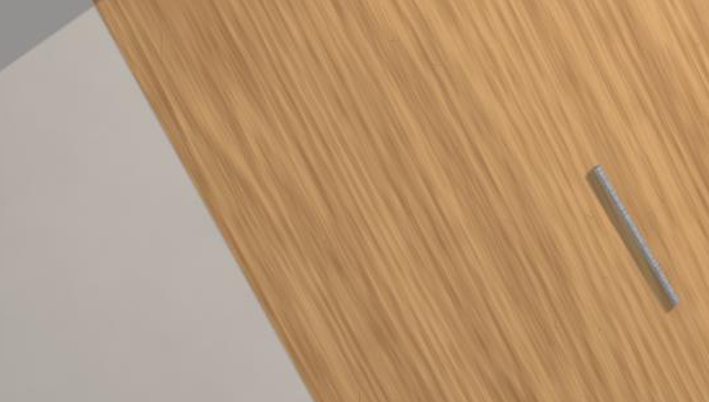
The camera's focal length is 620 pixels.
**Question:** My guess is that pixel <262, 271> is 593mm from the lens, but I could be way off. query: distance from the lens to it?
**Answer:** Approx. 281mm

